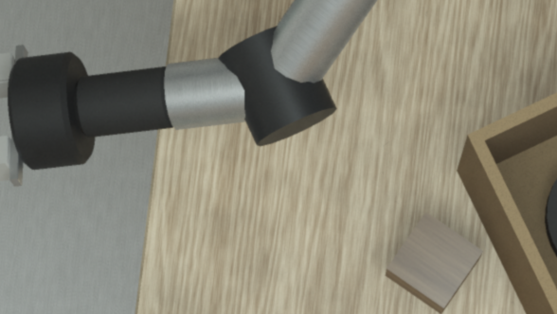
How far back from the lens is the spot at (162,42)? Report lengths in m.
2.93m.

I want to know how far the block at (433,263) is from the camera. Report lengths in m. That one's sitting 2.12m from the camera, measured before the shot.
2.12m.

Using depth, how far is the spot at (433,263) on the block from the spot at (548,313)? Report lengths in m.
0.12m.

